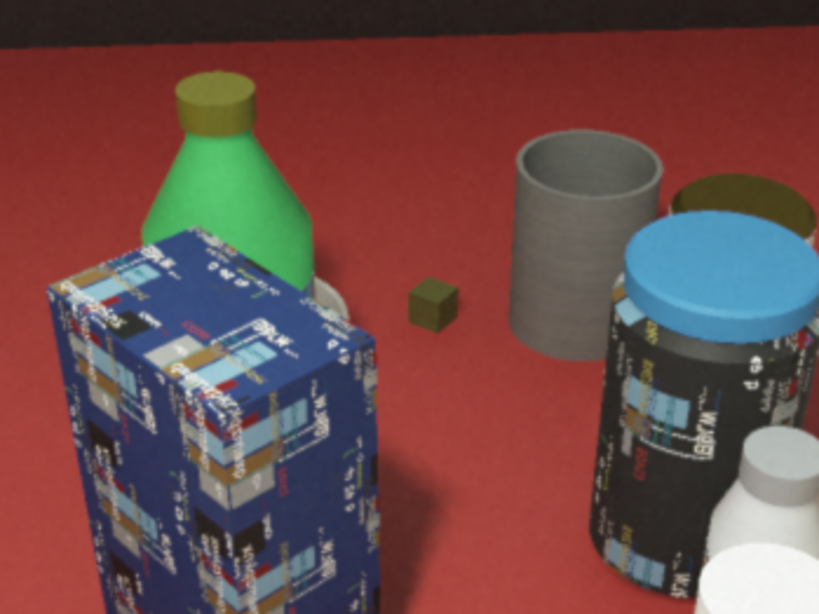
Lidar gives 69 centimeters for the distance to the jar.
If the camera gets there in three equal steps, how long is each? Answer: 23 centimeters.
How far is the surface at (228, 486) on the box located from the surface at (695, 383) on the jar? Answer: 24 centimeters.
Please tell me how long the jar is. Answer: 20.5 centimeters.
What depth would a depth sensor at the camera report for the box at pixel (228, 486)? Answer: 56.9 centimeters.
